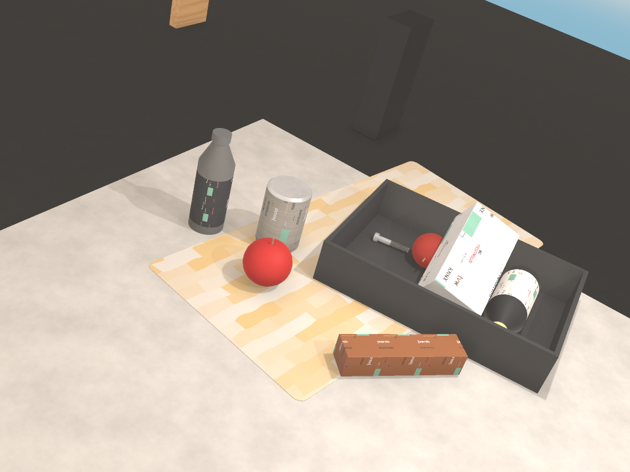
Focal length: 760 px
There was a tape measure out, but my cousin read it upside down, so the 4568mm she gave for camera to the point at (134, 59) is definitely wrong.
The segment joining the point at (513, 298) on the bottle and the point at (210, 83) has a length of 2466mm.
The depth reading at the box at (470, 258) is 1167mm.
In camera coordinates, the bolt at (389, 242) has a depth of 1319mm.
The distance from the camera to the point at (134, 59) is 3401mm.
